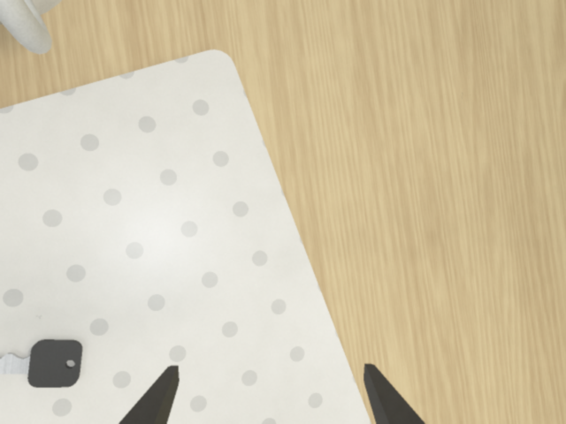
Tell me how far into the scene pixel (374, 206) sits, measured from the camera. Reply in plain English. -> Seen from the camera, pixel (374, 206) lies at a depth of 9.1 inches.
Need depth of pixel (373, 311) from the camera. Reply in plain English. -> Along the camera's viewing axis, pixel (373, 311) is 9.1 inches out.
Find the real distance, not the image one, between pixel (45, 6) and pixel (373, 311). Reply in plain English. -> Straight-line distance, pixel (45, 6) to pixel (373, 311): 9 inches.
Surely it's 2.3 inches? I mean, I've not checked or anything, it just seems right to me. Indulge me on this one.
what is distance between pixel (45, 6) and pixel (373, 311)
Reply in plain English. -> The segment joining pixel (45, 6) and pixel (373, 311) has a length of 9 inches.
